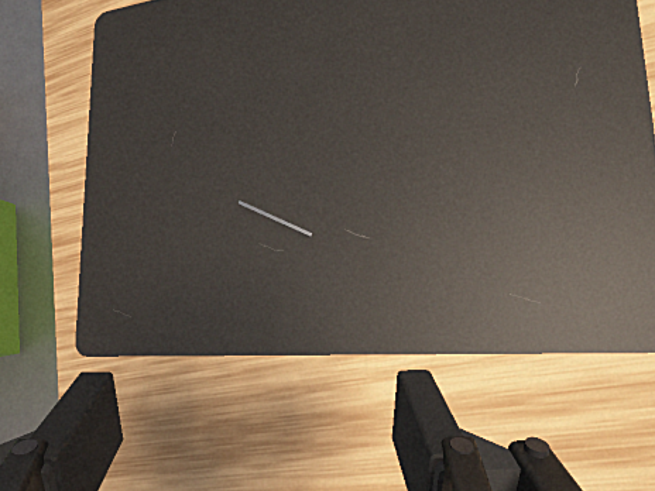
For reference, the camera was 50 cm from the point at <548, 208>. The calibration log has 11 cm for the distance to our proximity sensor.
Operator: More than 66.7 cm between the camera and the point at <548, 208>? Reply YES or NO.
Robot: NO
